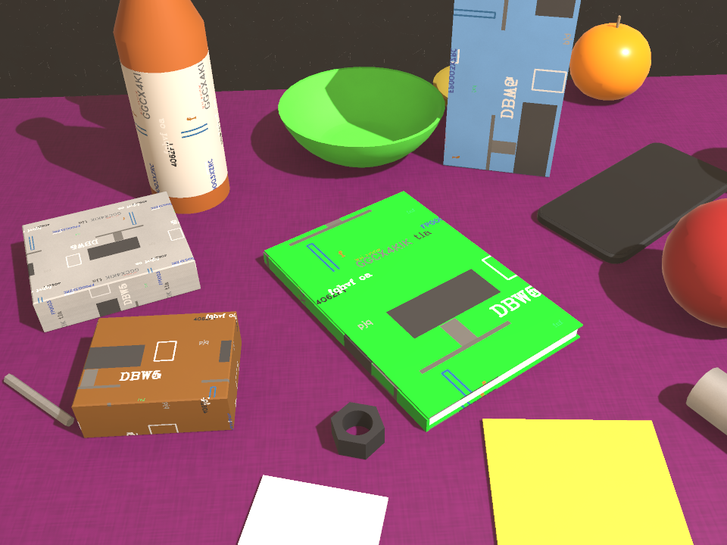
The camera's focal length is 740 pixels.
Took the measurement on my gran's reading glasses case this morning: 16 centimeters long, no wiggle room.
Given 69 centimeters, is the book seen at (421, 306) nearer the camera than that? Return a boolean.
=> True
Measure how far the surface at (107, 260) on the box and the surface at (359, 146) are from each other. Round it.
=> Just about 20 centimeters.
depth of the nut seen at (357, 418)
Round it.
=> About 41 centimeters.
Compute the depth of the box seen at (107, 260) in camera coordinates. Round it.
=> It's roughly 48 centimeters from the lens.
